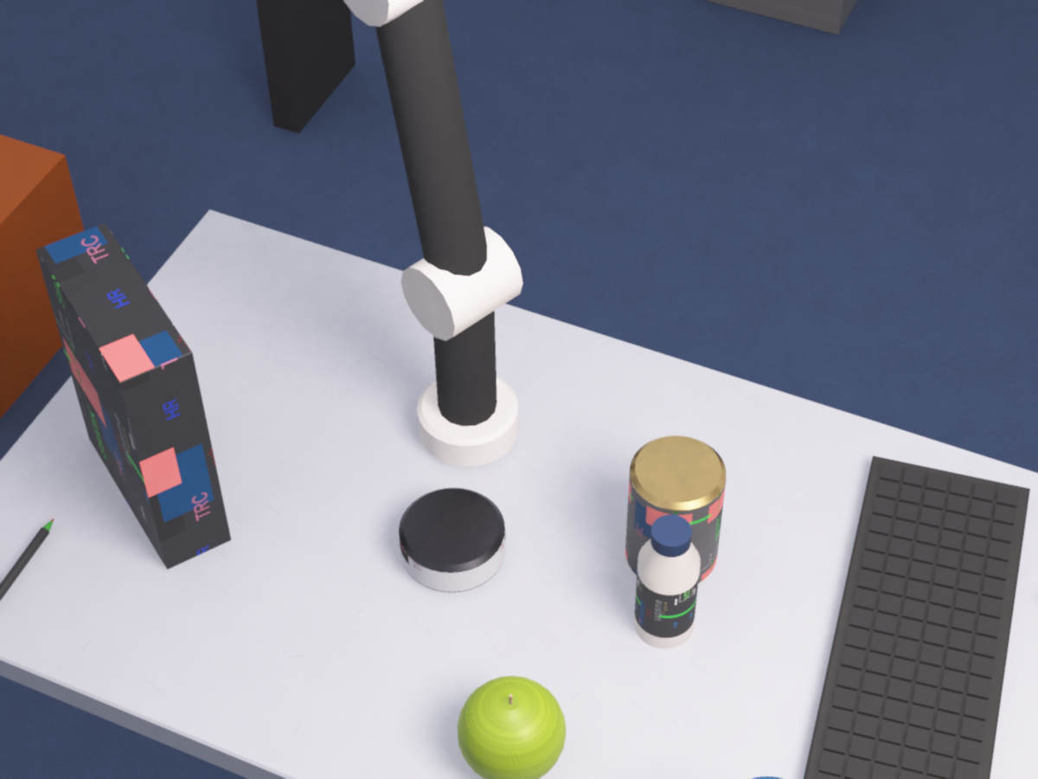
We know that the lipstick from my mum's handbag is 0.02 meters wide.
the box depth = 1.34 meters
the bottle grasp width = 0.05 meters
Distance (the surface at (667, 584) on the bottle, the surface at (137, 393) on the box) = 0.41 meters
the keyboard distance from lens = 1.42 meters
